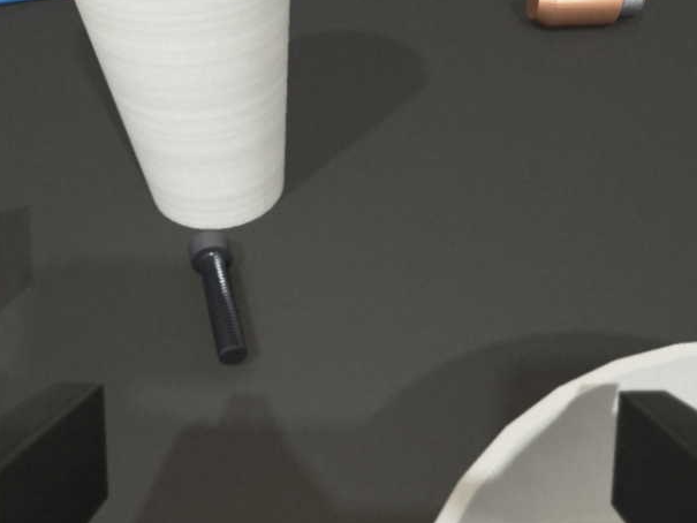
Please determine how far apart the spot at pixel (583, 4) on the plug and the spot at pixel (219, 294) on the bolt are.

Around 223mm

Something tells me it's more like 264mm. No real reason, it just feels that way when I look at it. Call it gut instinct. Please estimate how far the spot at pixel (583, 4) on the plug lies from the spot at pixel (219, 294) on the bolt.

Around 223mm

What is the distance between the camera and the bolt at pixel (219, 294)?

Around 187mm

